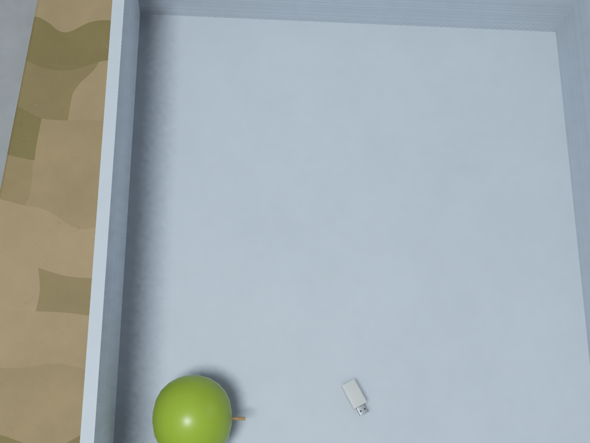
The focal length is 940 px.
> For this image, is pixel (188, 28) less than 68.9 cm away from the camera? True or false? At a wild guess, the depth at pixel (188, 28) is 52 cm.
False
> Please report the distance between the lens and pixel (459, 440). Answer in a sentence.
Pixel (459, 440) is at a depth of 74 cm.
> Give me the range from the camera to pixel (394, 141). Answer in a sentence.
The camera sees pixel (394, 141) at a depth of 82 cm.
